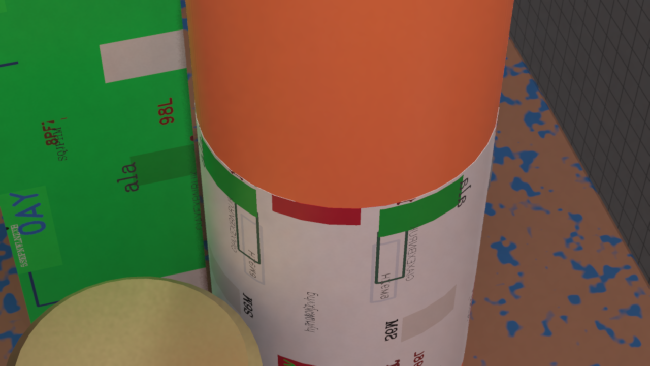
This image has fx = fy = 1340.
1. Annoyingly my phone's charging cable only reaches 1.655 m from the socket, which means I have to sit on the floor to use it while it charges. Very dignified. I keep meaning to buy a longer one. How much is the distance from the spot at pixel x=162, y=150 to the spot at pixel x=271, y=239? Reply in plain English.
approx 0.099 m
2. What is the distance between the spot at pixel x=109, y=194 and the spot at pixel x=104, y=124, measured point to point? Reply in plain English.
Straight line: 0.034 m.
